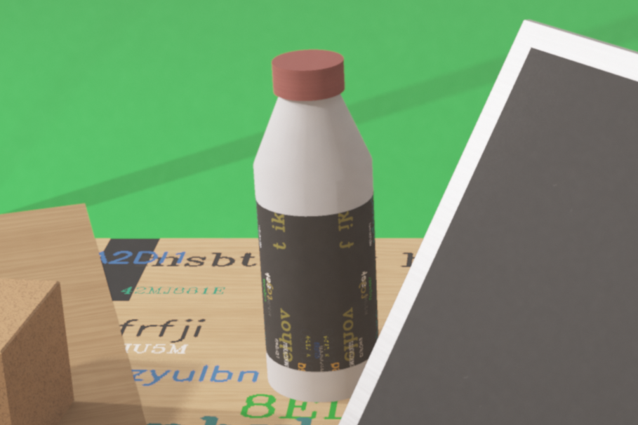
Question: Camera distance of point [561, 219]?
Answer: 49.7 centimeters.

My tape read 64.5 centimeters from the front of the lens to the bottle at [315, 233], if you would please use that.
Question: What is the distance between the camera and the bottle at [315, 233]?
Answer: It's 64.5 centimeters.

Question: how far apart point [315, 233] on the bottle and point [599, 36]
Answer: I get 276.1 centimeters.

